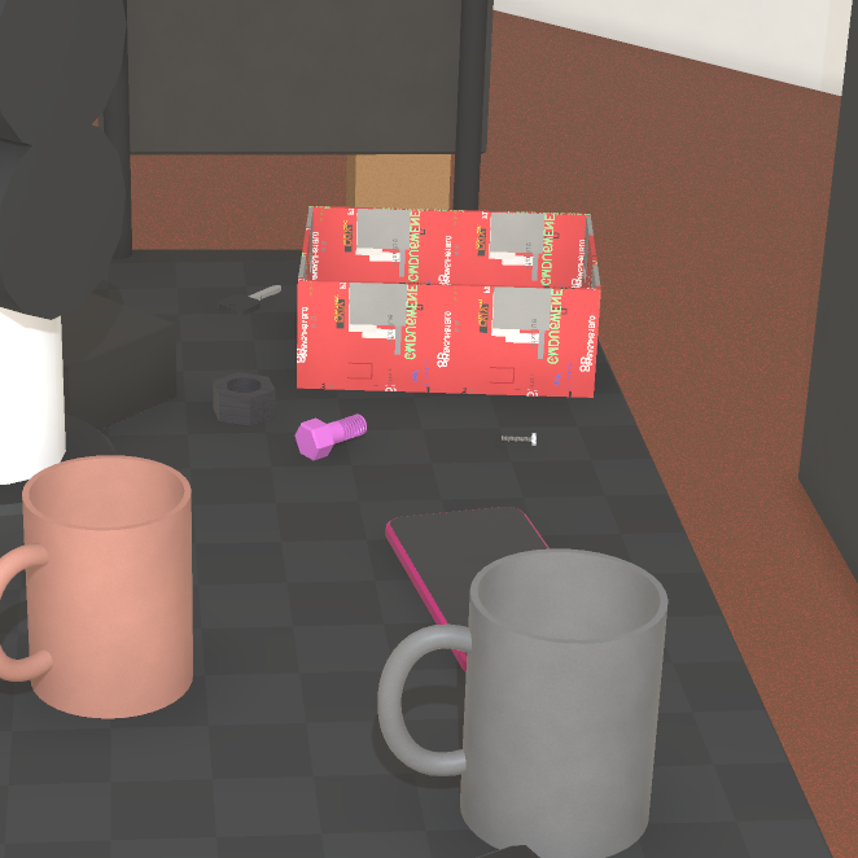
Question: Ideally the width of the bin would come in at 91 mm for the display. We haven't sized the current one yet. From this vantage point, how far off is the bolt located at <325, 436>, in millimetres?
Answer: 1341

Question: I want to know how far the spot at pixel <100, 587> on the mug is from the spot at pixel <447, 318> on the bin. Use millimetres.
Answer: 397

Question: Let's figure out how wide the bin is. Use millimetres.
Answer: 169

